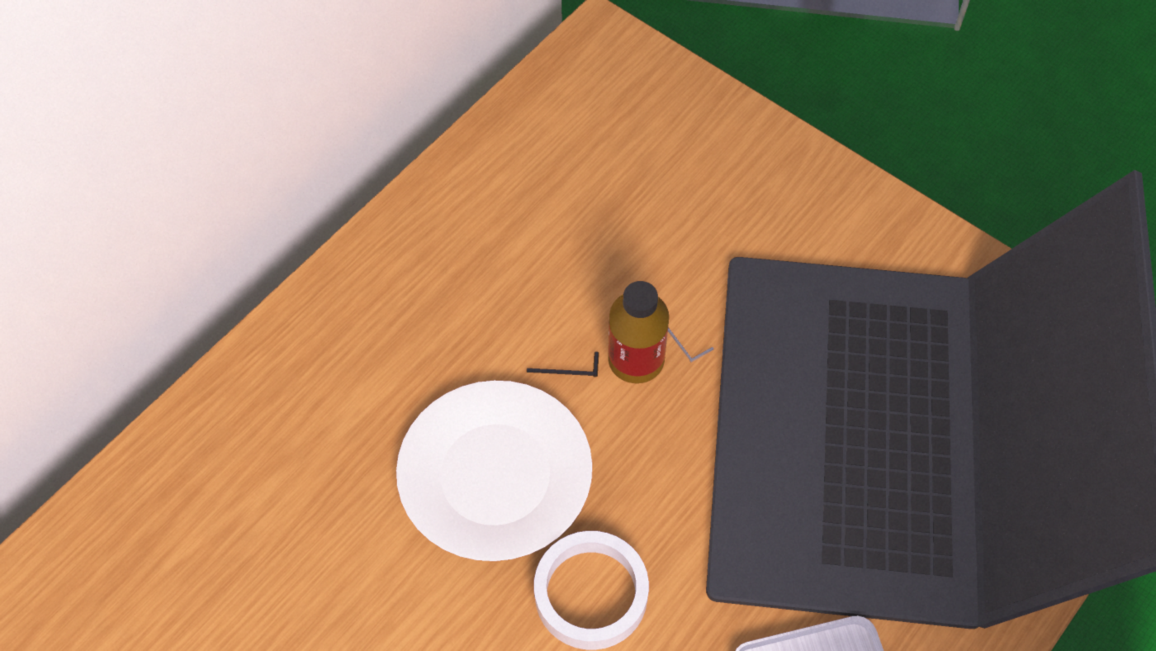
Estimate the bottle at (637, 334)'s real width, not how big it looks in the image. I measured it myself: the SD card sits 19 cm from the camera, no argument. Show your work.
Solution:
Depth ≈ 124.1 cm
Endpoints: (608, 330), (667, 333)
Span in the image = √((667 - 608)² + (333 - 330)²) = 59 px
Focal length ≈ 1410 px
Real span = depth · span in the image / focal length = 124.1 · 59 / 1410 = 5.2 cm
